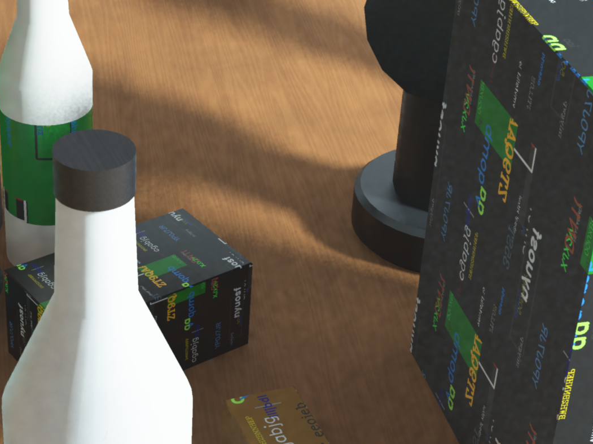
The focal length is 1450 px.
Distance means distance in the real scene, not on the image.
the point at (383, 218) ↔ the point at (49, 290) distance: 25.5 centimetres.
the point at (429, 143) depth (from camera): 97.8 centimetres.
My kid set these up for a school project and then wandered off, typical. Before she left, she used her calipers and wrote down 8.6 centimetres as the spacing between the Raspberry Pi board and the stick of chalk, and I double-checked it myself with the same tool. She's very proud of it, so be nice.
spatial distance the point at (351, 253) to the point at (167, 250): 17.1 centimetres.
